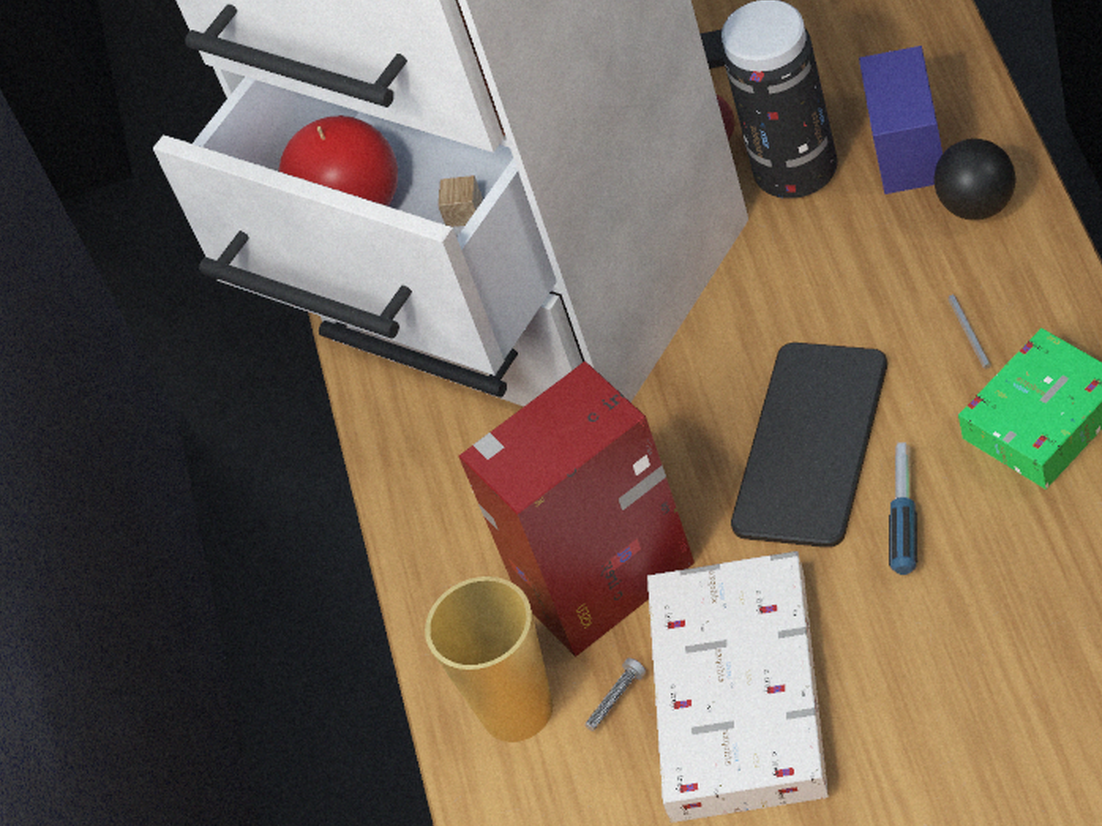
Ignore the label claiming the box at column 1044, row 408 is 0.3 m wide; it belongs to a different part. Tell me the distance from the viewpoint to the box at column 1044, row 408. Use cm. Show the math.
True size ≈ 9.3 cm
Endpoints: (995, 459), (1090, 357)
Apparent size = √((1090 − 995)² + (459 − 357)²) = 139 px
Focal length ≈ 2940 px
Distance from the camera = focal length × true size / apparent size = 2940 × 9.3 / 139 = 196.7 cm
